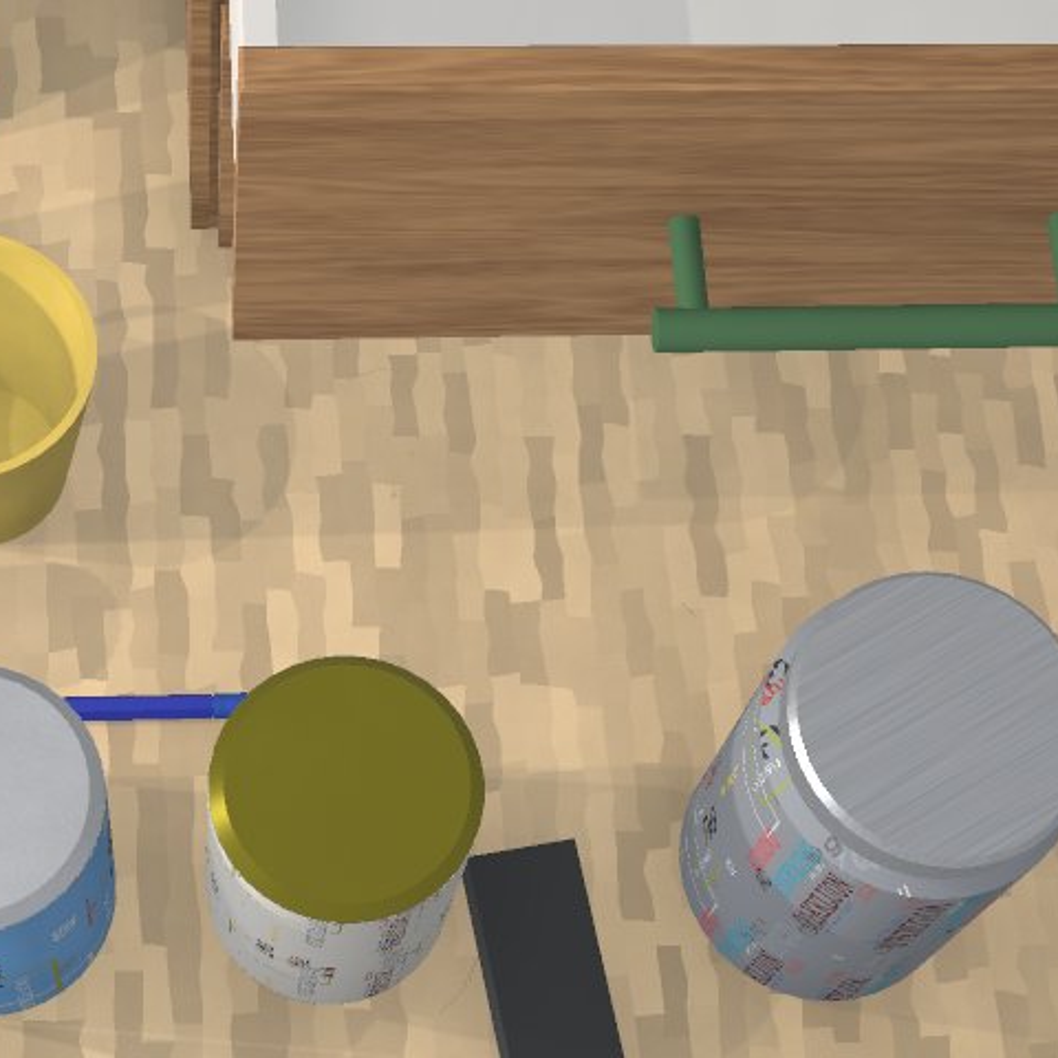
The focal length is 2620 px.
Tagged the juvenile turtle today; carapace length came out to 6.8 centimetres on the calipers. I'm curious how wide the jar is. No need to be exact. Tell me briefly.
Around 8 centimetres, I'd say.

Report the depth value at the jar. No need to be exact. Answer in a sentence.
It's 66 centimetres away.

